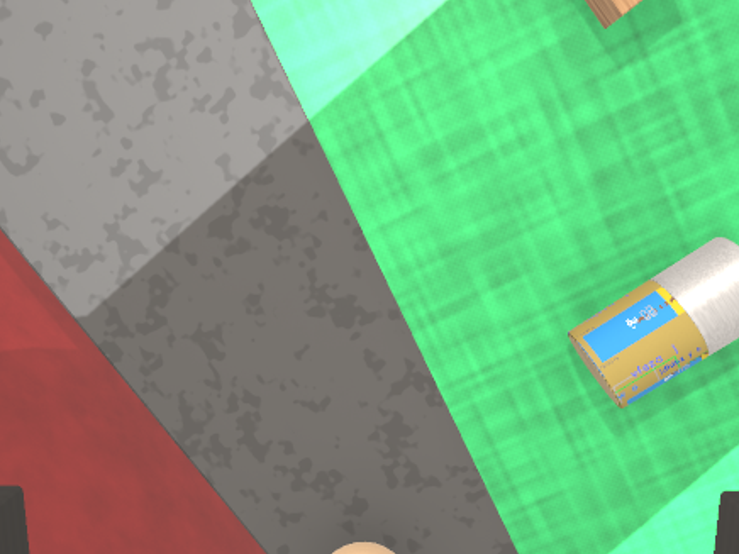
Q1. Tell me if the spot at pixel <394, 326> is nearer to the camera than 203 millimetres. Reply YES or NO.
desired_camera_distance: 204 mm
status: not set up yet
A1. NO.

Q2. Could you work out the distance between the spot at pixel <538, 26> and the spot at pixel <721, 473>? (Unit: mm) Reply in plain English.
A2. The straight-line distance between the spot at pixel <538, 26> and the spot at pixel <721, 473> is 186 millimetres.

